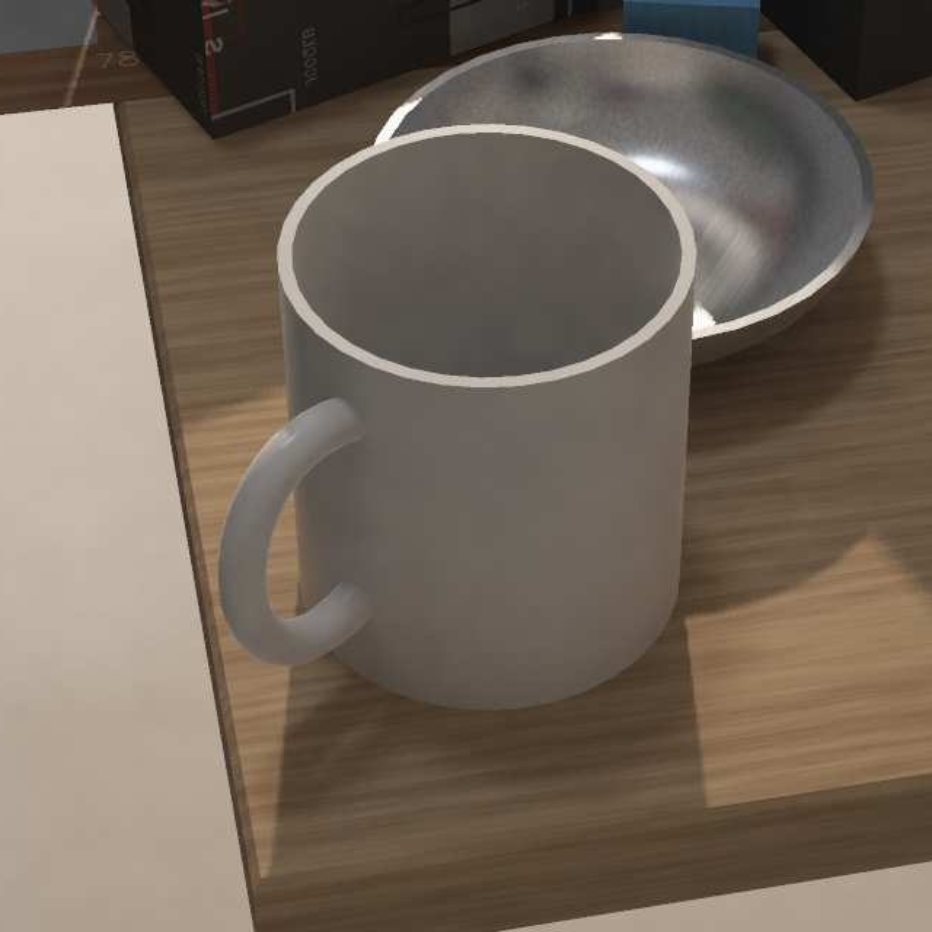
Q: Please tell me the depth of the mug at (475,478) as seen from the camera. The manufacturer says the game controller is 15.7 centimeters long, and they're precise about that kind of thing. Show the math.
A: Actual size ≈ 12.7 cm
Endpoints: (422, 700), (535, 129)
Apparent size = √((535 − 422)² + (700 − 129)²) = 582 px
Focal length ≈ 3000 px
Depth = focal length × actual size / apparent size = 3000 × 12.7 / 582 = 65.5 cm
